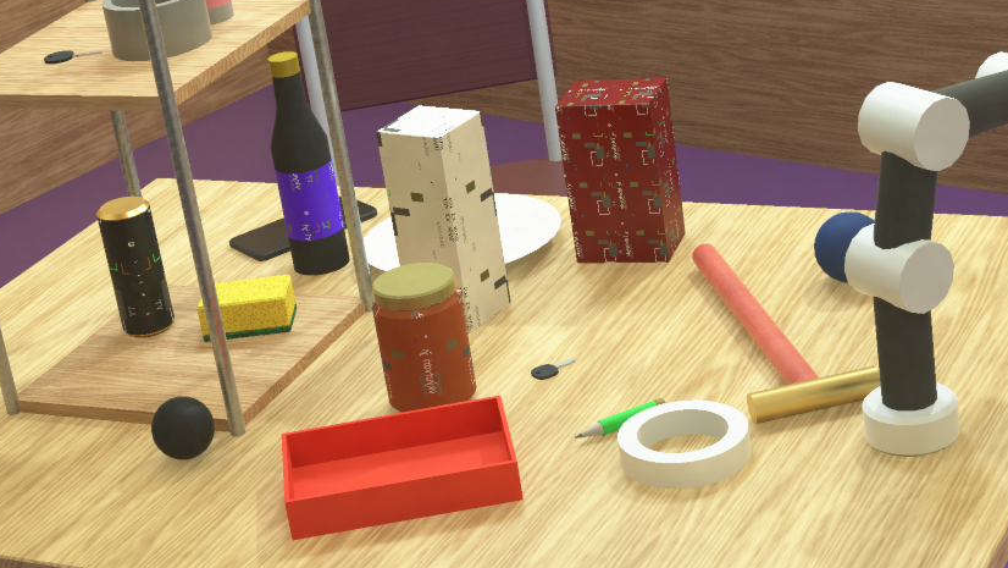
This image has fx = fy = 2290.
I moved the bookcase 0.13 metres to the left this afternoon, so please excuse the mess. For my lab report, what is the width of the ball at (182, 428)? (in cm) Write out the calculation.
Distance ≈ 202.2 cm
Endpoints: (151, 428), (214, 428)
Span in pixels = 214 - 151 = 63 px
True span = distance * span in pixels / focal length = 202.2 * 63 / 2290 = 5.6 cm
